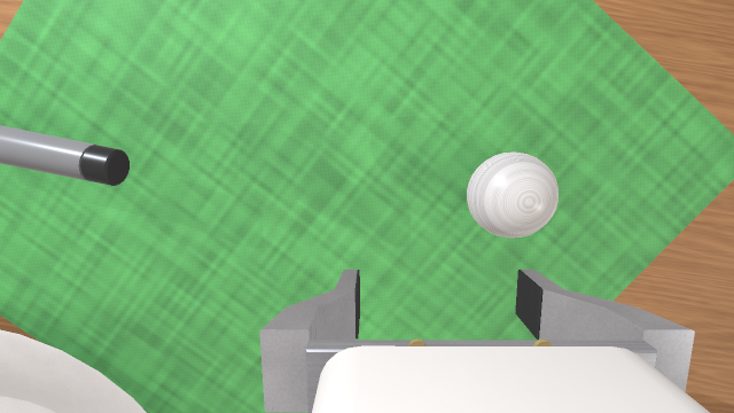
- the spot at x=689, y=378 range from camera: 209mm
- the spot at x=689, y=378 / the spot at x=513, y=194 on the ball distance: 172mm
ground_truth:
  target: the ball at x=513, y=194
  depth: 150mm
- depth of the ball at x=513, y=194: 150mm
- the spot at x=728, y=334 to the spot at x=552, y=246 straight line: 114mm
